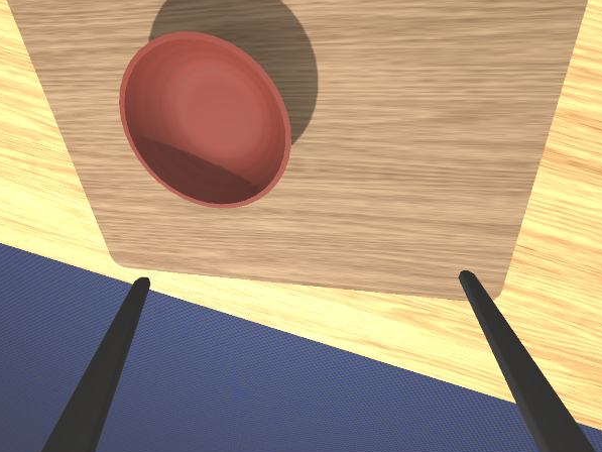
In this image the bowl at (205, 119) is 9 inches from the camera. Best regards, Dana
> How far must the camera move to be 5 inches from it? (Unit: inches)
4 inches.
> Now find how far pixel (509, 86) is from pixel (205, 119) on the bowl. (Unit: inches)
6.4 inches.
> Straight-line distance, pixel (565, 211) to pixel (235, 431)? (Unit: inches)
75.9 inches.
